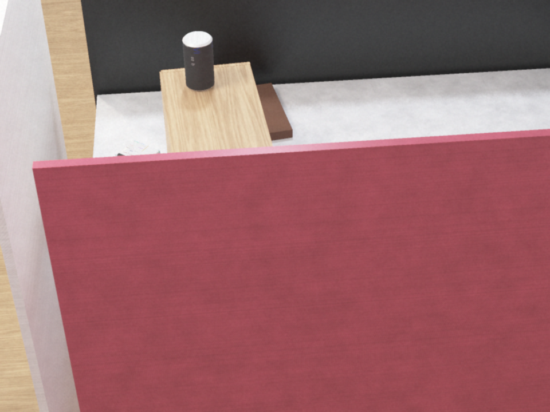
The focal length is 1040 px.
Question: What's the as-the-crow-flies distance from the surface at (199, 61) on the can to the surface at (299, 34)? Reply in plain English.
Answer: The 3D distance between the surface at (199, 61) on the can and the surface at (299, 34) comes to 2 ft.

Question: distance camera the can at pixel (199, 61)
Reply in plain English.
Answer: The camera is separated from the can at pixel (199, 61) by 7.5 ft.

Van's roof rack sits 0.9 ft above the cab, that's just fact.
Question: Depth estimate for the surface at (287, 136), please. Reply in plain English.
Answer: Measured from the camera, the surface at (287, 136) is 8.9 ft away.

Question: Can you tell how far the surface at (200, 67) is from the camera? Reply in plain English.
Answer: The surface at (200, 67) has a depth from the camera of 7.6 ft.

